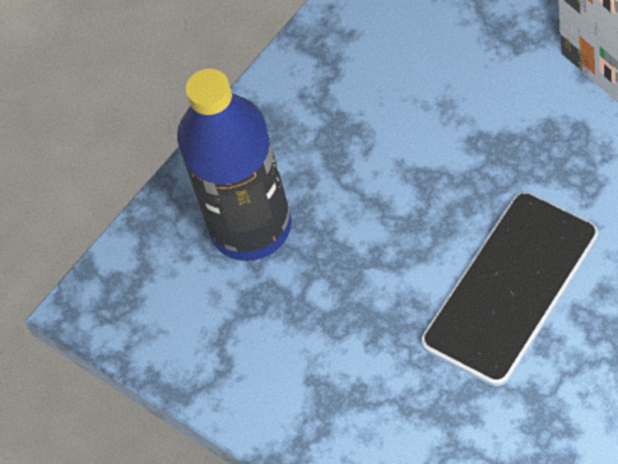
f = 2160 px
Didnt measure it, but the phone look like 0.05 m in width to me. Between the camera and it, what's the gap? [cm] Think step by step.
True size ~ 7.5 cm
Endpoints: (470, 262), (551, 313)
Size in pixels = sqrt((551 - 470)**2 + (313 - 262)**2) = 96 px
Distance from the camera = focal length * true size / size in pixels = 2160 * 7.5 / 96 = 168.8 cm
